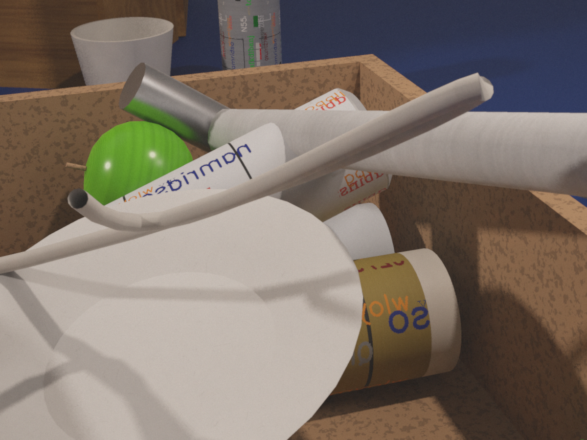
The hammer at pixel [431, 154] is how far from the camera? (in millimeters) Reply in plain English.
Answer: I'd say 328mm.
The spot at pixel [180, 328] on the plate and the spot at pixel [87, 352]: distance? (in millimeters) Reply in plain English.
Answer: About 38mm.
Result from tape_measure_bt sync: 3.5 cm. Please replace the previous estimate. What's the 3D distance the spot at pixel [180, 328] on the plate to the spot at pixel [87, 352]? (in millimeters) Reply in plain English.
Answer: You said it's 35mm.
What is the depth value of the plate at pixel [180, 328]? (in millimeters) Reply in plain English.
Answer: That's 349mm.
